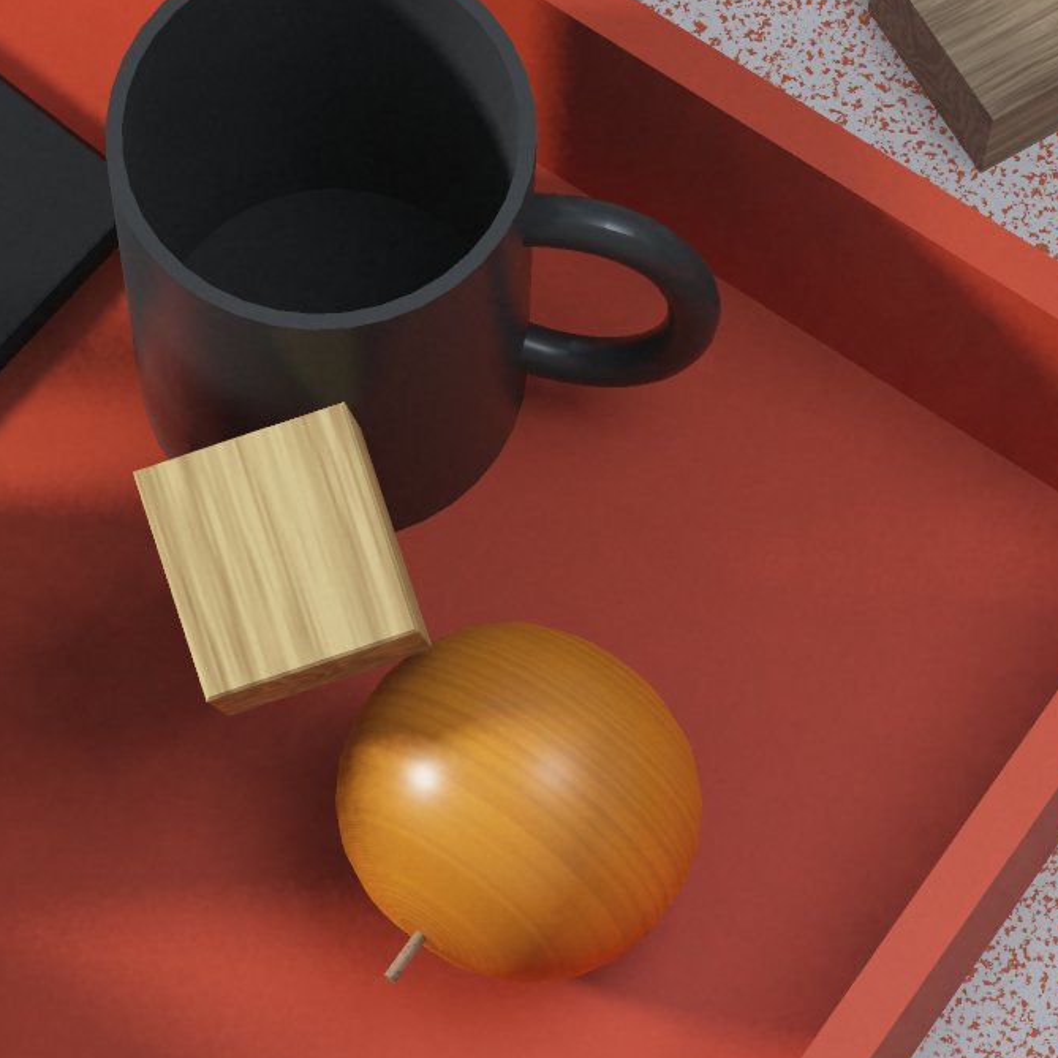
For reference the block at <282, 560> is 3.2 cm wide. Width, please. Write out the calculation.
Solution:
Real size = 3.2 cm (given)
So the width is 3.2 cm.
